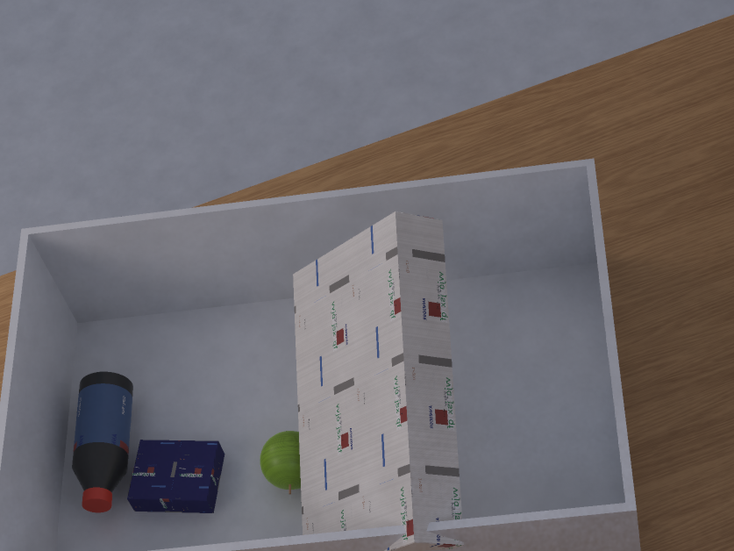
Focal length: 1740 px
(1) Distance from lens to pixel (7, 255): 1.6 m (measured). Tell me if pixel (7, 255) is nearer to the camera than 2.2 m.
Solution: Yes
